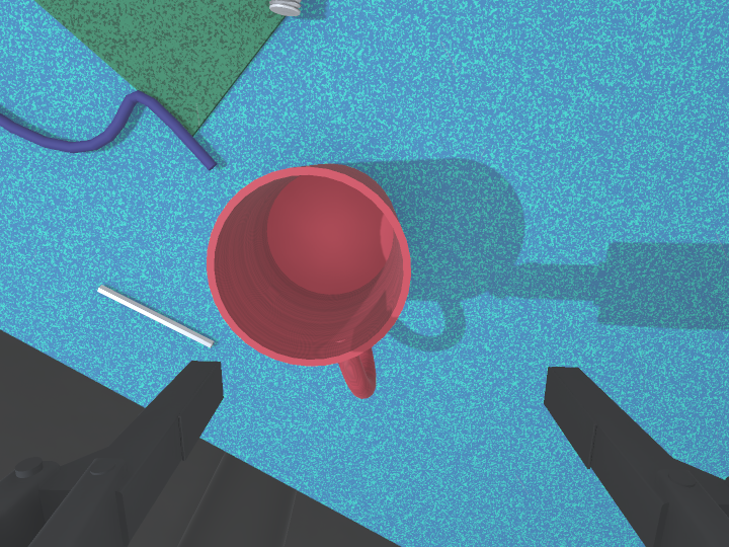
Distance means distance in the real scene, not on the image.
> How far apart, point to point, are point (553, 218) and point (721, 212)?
0.097 metres
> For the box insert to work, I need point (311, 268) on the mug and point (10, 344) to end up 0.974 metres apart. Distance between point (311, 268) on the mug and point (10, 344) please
I'd say 0.501 metres.
